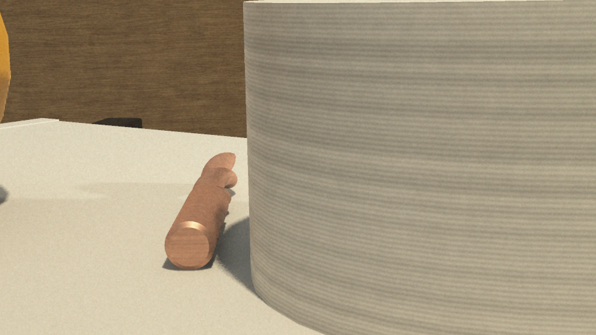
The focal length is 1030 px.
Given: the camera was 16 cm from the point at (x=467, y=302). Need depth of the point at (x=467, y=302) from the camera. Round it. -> 16 cm
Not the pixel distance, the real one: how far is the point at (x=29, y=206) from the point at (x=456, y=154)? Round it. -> ~17 cm
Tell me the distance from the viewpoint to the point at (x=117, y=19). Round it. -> ~430 cm
